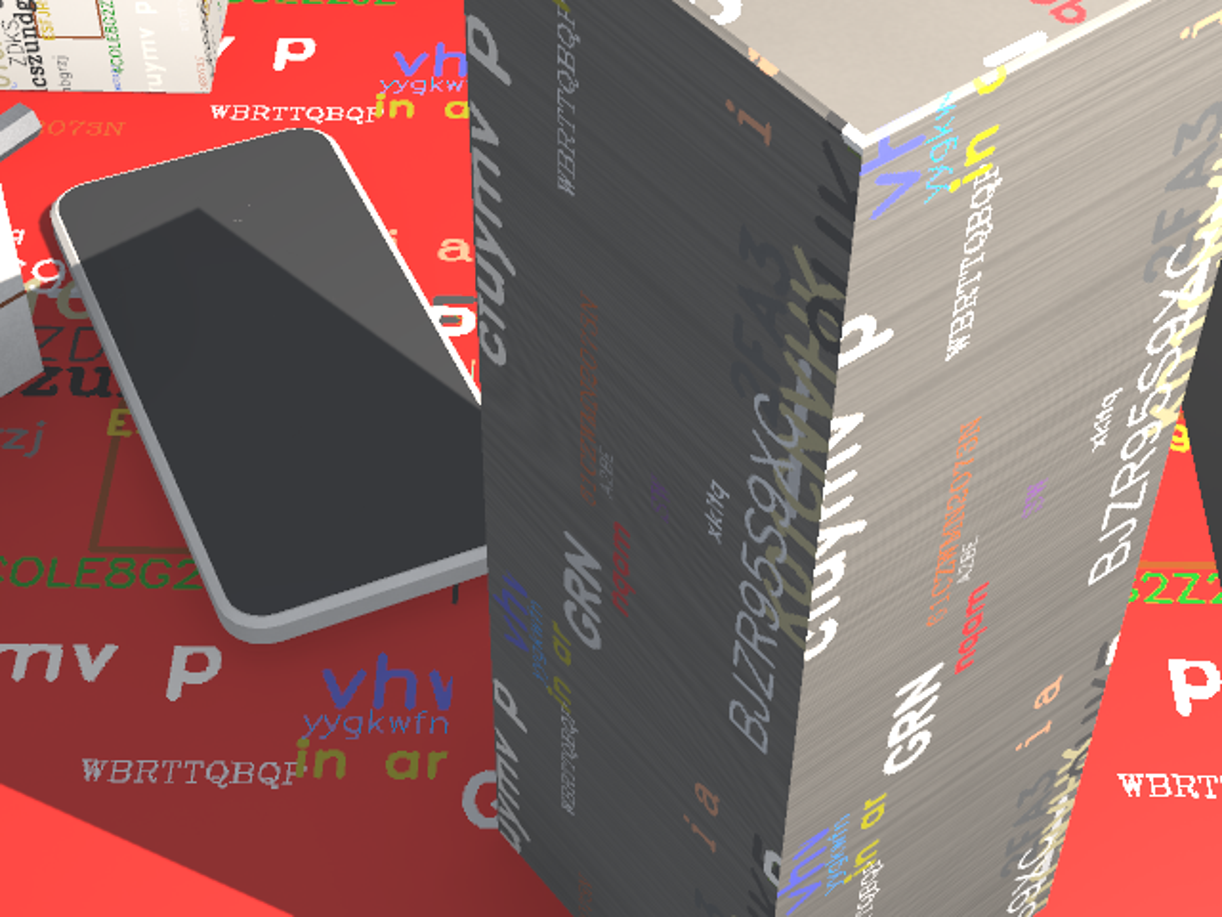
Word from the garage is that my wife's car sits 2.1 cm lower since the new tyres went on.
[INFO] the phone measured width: 7.1 cm
